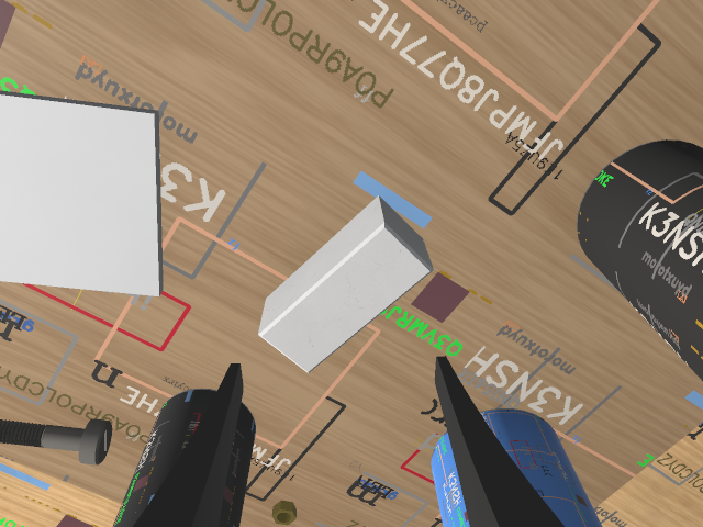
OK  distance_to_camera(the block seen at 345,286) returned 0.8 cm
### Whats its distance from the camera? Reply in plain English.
That 0.8 cm doesn't fit this picture. I'd estimate 23 cm.

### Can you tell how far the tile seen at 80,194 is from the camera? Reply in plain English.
Maybe 23 cm.

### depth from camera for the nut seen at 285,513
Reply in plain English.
That's 34 cm.

